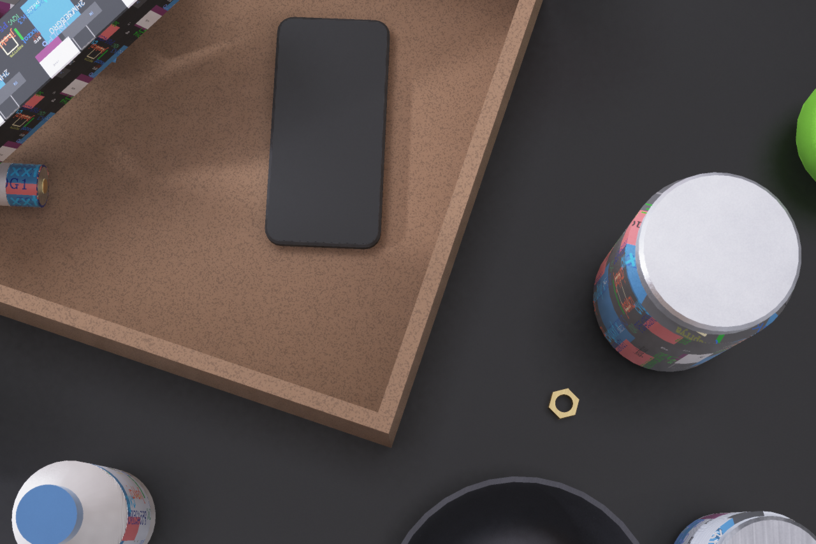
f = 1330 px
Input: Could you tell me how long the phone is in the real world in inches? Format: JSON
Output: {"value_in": 5.7}
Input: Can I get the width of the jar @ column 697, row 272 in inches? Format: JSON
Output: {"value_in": 3.4}
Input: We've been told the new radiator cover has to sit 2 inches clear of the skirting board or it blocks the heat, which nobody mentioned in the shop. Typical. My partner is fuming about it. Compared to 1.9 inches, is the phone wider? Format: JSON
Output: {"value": true}
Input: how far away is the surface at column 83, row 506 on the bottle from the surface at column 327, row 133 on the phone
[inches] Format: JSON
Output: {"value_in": 10.8}
